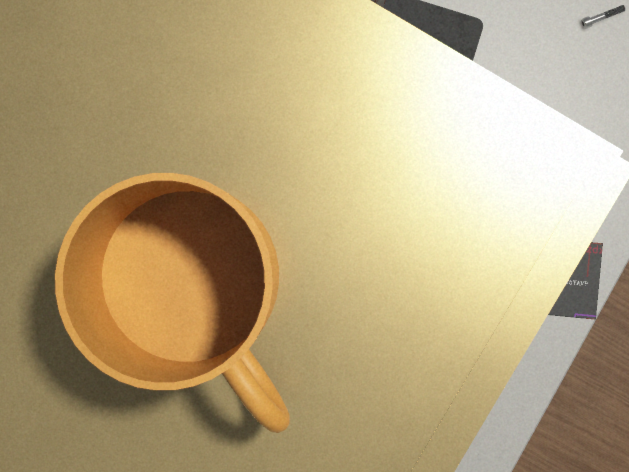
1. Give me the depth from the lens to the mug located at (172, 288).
469 mm
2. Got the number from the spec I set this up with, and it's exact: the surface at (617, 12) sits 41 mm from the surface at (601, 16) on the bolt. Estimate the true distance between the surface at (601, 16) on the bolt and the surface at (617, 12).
41 mm
